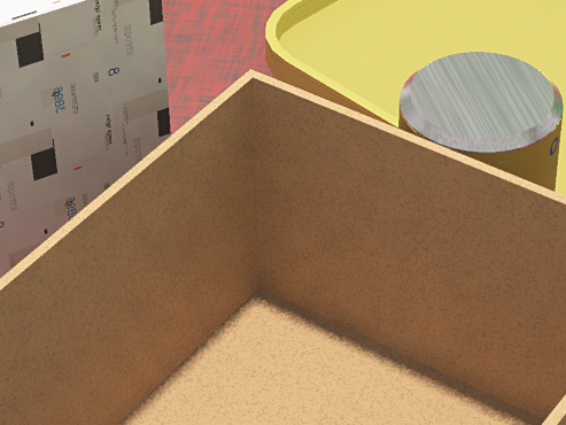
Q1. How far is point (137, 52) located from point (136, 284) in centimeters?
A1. 9

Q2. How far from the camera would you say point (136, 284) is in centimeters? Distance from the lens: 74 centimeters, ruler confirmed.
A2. 74

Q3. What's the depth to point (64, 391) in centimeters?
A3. 72

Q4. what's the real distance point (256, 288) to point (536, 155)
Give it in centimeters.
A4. 16

